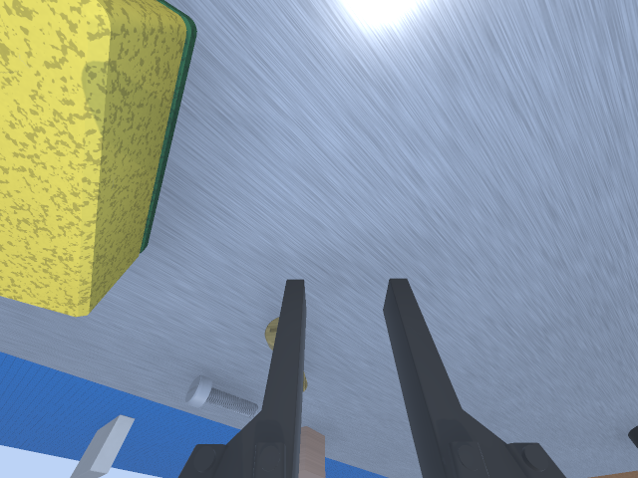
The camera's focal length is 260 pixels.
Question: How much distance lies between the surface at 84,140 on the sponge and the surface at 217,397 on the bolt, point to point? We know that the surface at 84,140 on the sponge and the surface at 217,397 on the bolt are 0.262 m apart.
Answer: 0.262 m

